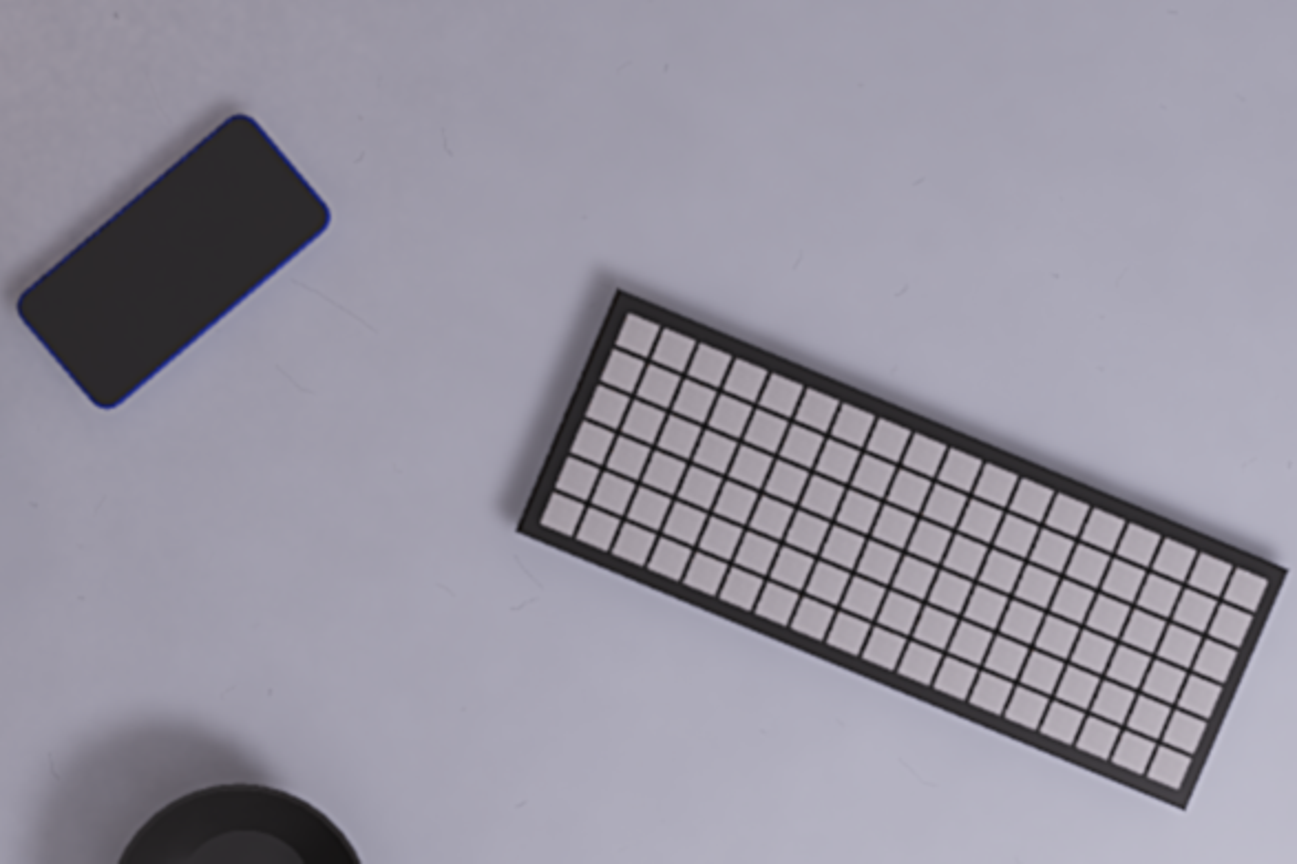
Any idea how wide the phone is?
Roughly 0.07 m.

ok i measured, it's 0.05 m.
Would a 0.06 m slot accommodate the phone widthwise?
yes

